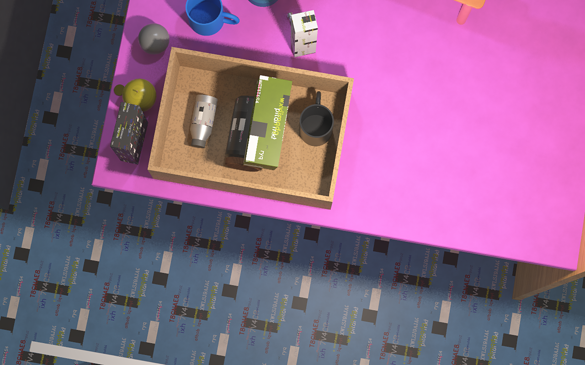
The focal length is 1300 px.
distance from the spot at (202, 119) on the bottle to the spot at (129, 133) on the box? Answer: approx. 0.19 metres
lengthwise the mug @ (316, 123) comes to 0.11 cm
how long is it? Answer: I think there's been a mix-up: it looks like 0.11 metres, not 0.11 cm.
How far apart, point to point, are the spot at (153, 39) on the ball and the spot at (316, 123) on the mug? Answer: approx. 0.39 metres
